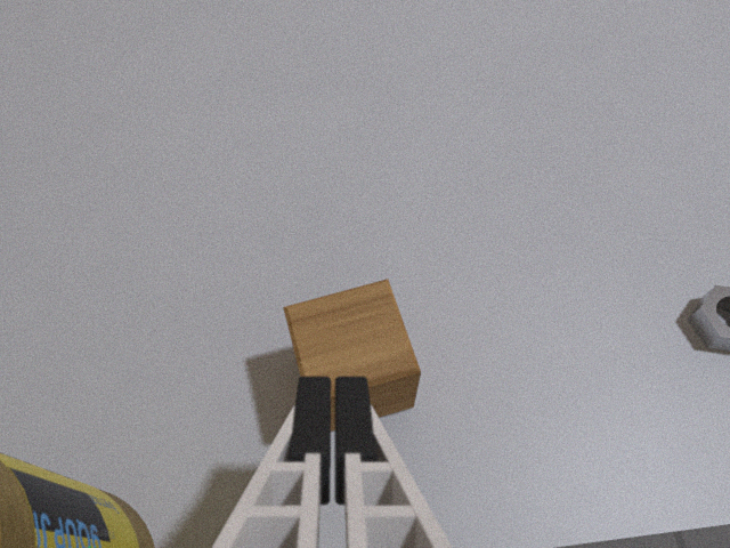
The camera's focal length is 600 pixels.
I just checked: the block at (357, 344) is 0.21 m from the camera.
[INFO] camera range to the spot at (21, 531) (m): 0.14
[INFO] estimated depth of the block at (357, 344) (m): 0.21
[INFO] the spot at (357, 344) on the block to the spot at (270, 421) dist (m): 0.06
